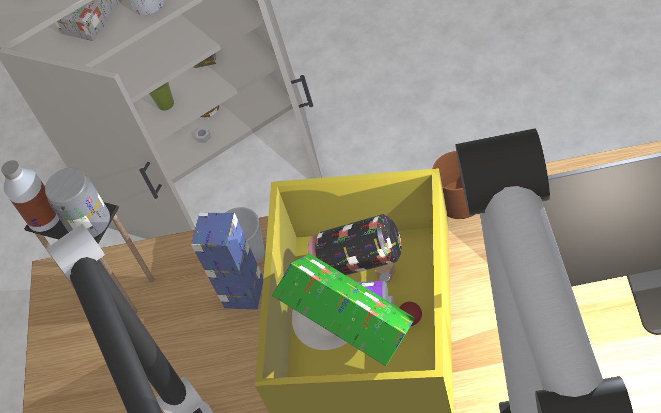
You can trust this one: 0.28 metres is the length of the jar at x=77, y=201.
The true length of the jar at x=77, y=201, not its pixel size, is 0.28 metres.
